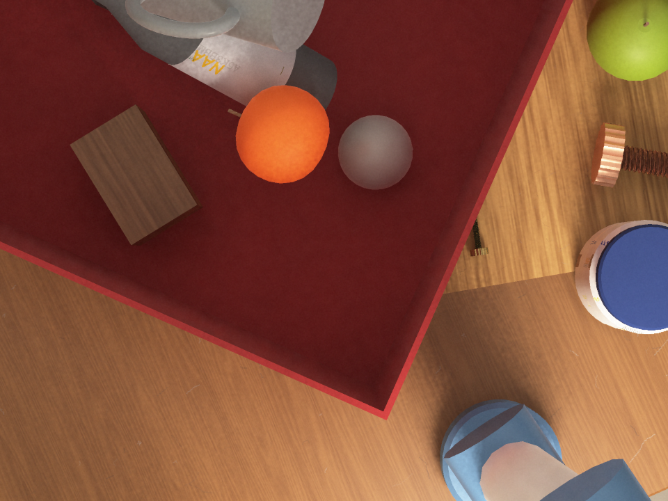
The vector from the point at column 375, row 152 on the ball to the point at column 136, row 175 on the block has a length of 18 centimetres.
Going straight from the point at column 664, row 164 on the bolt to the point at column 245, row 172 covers 32 centimetres.
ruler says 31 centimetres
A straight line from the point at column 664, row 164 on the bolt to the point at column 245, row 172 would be 31 centimetres long.
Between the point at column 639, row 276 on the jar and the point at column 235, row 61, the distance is 32 centimetres.
